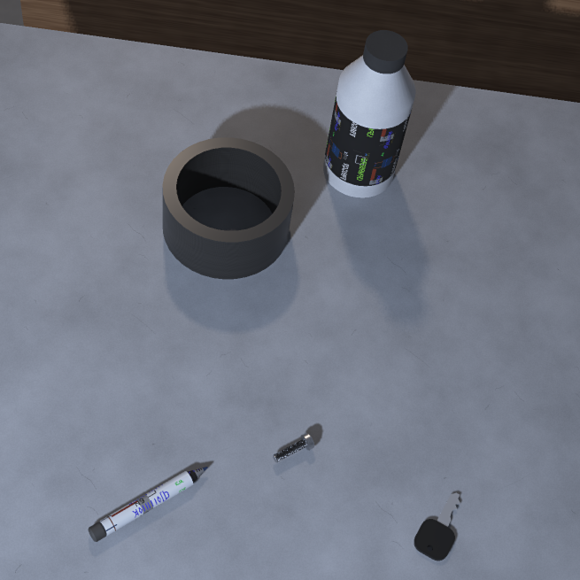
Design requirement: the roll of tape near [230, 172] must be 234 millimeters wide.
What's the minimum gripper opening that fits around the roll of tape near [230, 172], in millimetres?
The roll of tape near [230, 172]: about 92 millimeters.
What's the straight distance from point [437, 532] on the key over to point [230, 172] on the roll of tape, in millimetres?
Approximately 311 millimeters.
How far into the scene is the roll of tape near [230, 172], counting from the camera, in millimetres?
862 millimeters or so.
